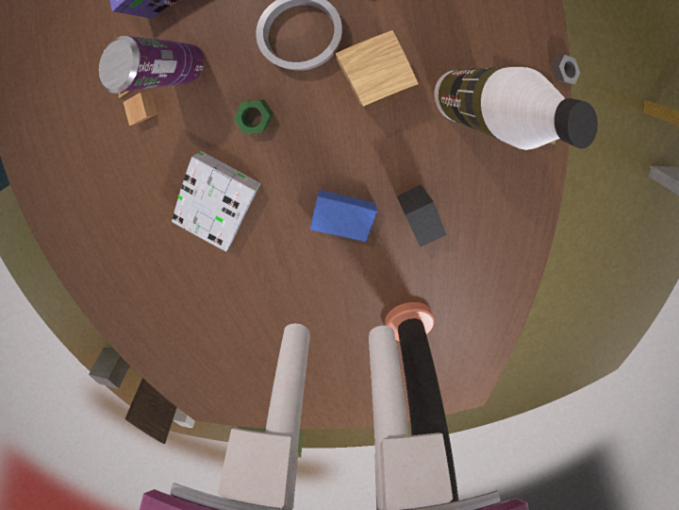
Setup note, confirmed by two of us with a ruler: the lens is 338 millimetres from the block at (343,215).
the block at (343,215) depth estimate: 338 millimetres
